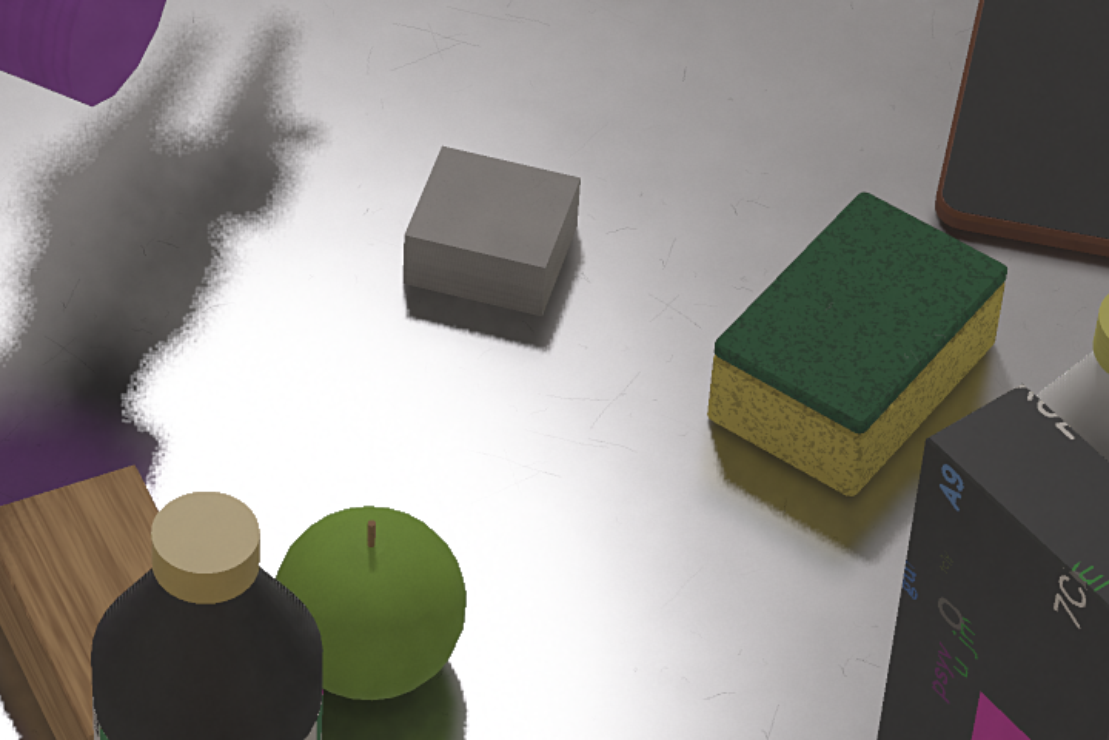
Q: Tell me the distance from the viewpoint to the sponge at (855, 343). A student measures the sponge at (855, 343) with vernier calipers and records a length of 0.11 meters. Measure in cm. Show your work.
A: Physical size = 11.0 cm (your figure)
Endpoints: (759, 446), (951, 237)
Size in pixels = √((951 − 759)² + (446 − 237)²) = 284 px
Focal length ≈ 4580 px
Distance = focal length × physical size ÷ size in pixels = 4580 × 11.0 ÷ 284 = 177.4 cm
